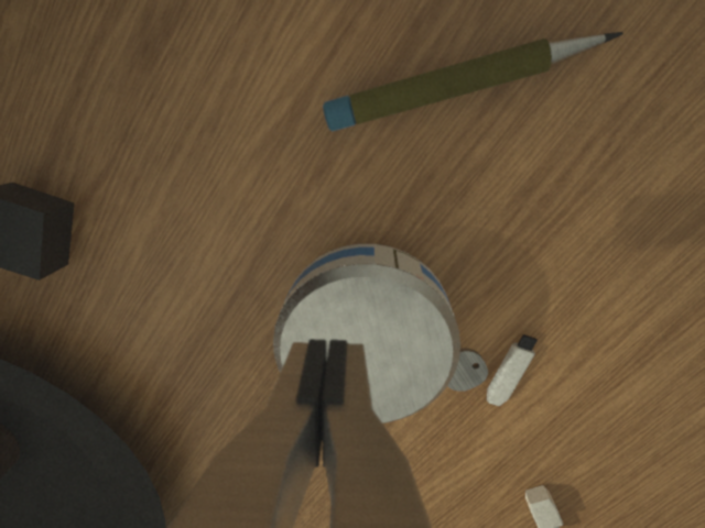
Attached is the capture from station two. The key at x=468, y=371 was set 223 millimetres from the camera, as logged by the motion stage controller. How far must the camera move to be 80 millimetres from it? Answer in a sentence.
It works out to 143 millimetres.
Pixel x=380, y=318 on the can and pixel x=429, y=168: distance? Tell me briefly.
71 millimetres
